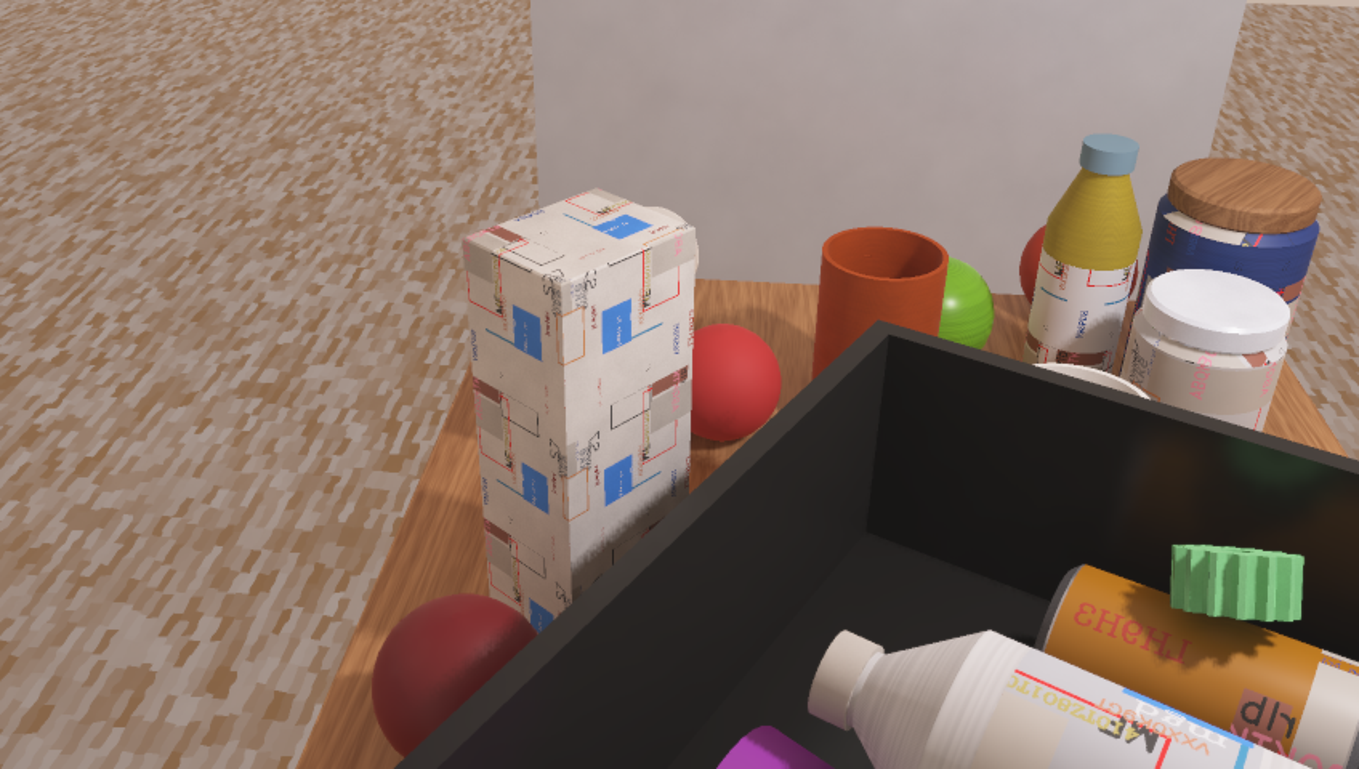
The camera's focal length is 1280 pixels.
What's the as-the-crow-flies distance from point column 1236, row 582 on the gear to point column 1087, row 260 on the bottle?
276mm
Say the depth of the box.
504mm
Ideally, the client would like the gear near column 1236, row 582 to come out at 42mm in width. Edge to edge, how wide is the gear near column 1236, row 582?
26mm
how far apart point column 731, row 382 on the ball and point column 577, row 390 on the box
203mm
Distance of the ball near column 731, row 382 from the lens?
695mm
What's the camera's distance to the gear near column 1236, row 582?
480mm
